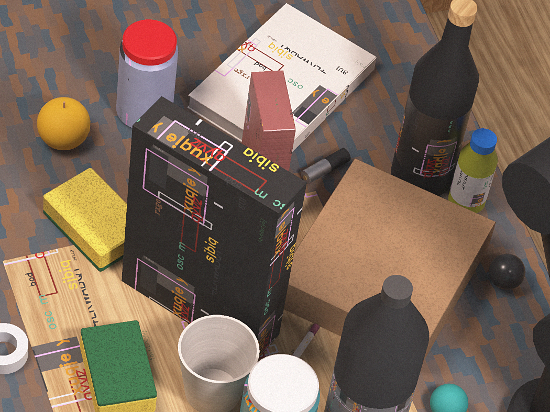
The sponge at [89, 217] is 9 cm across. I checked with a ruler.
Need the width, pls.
9 cm
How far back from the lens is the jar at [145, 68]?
about 274 cm
